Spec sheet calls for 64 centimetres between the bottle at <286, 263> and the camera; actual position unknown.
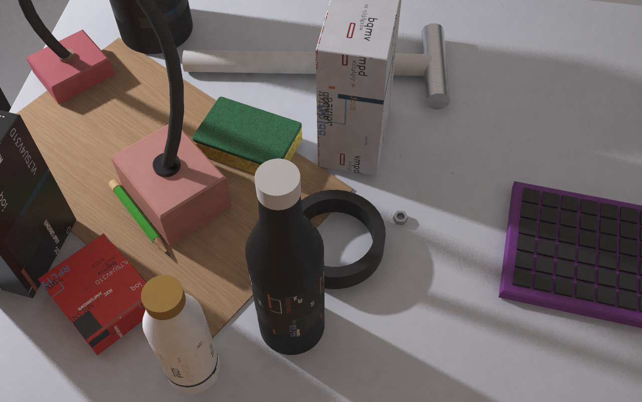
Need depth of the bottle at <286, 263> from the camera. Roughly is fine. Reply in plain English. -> Somewhere near 52 centimetres.
